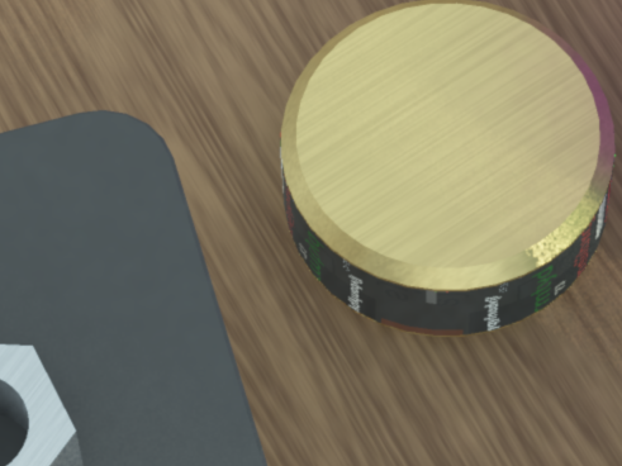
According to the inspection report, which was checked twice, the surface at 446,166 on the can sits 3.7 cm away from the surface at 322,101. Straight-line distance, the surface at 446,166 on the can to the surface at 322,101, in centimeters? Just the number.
3.7
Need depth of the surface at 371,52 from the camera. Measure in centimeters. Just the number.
84.2
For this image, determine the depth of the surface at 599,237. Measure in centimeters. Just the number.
84.6
